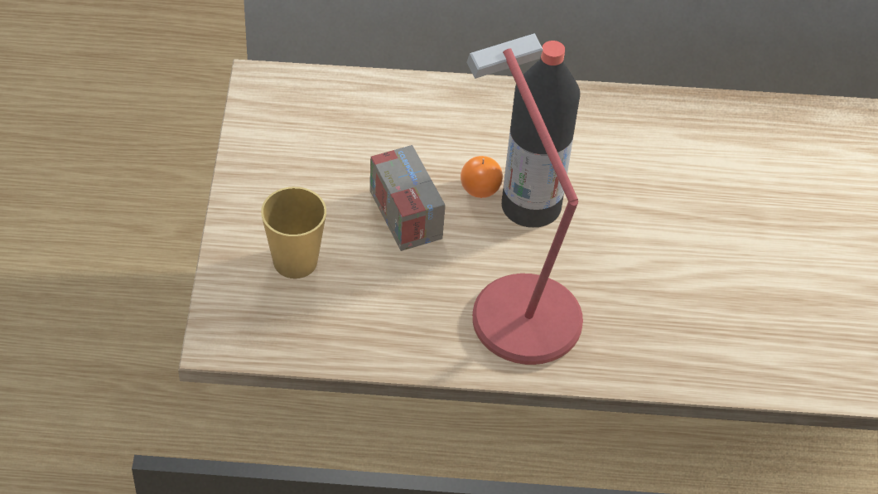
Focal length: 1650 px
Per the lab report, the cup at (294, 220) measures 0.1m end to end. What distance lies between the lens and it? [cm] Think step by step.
Actual size = 10.0 cm (as stated)
Edge pixels: (293, 186), (293, 278)
Apparent size = 278 - 186 = 92 px
Depth = focal length × actual size / apparent size = 1650 × 10.0 / 92 = 179.3 cm
